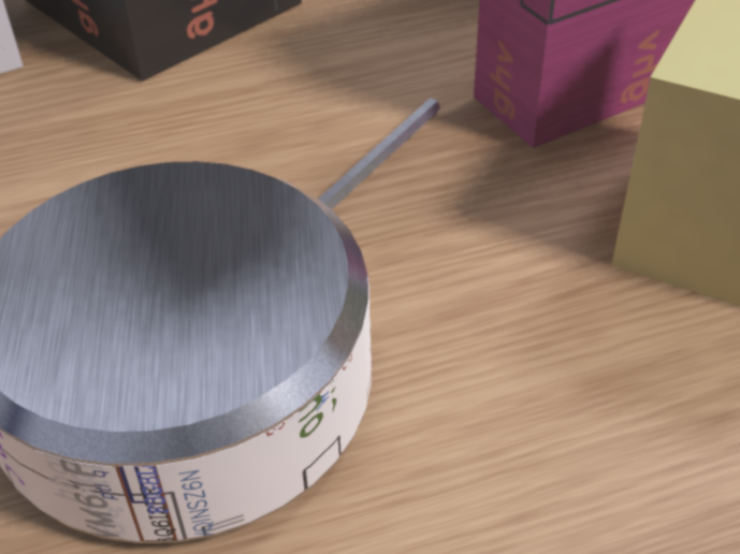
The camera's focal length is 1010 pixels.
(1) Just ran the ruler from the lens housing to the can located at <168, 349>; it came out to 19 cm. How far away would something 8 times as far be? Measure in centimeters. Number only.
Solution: 152
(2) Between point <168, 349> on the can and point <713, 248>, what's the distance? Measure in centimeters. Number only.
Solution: 12.8
